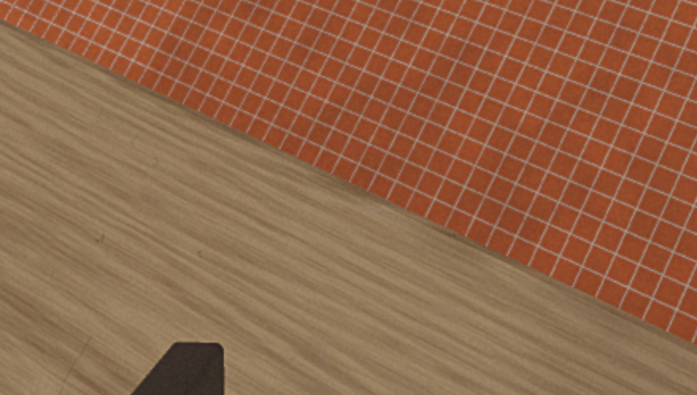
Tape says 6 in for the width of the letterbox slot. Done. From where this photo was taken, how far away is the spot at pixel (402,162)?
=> The distance between the lens and the spot at pixel (402,162) is 36 in.
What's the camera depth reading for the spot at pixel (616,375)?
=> Along the camera's viewing axis, the spot at pixel (616,375) is 8 in out.
